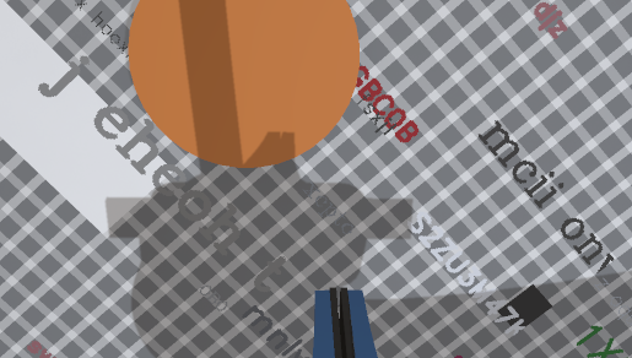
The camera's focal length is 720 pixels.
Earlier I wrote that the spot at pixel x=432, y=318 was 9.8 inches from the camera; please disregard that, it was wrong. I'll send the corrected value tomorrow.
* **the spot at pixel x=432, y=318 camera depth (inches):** 13.2
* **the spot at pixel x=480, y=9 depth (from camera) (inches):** 11.5
